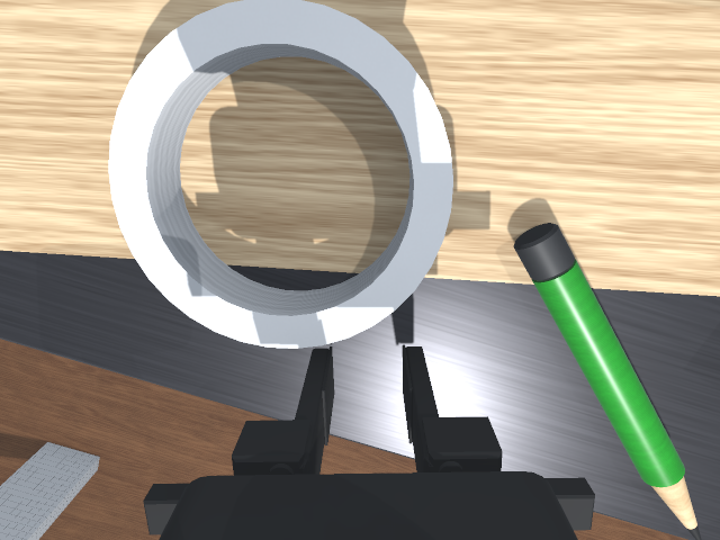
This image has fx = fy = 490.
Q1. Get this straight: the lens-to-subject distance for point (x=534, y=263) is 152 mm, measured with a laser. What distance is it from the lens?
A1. 152 mm

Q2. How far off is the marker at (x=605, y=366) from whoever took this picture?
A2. about 158 mm

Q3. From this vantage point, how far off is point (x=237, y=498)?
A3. about 89 mm

